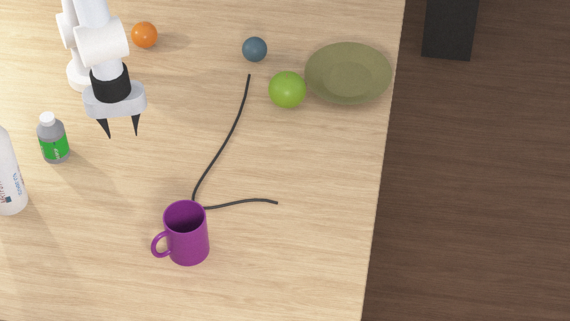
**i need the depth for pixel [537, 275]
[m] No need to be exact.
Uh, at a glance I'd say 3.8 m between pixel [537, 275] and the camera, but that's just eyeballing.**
2.8 m.

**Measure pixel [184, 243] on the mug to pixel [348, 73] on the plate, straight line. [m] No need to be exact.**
0.6 m.

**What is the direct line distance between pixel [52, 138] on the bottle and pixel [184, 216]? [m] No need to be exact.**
0.3 m.

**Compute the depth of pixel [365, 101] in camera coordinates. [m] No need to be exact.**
2.3 m.

